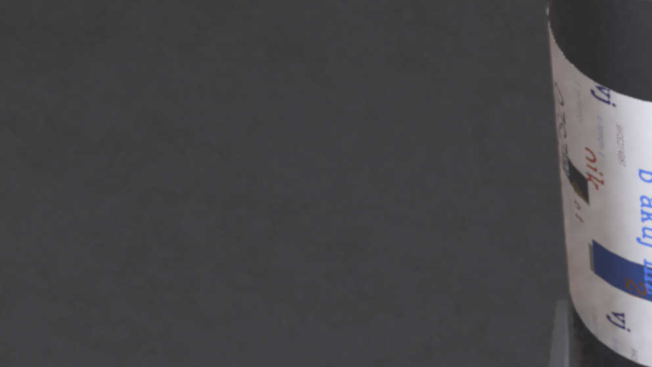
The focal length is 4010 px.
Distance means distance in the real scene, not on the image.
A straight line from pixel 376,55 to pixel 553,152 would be 0.16 meters long.
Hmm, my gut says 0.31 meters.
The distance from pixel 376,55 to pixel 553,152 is 0.16 meters.
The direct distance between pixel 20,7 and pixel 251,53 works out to 0.17 meters.
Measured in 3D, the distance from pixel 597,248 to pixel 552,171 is 1.59 meters.
